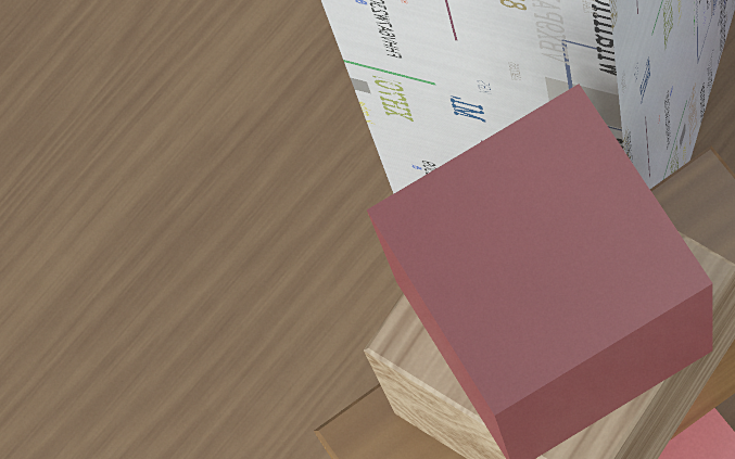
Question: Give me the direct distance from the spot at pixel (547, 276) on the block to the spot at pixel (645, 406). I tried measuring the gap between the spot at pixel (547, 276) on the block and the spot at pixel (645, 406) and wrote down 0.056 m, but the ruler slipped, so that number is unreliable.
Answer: About 0.044 m apart.

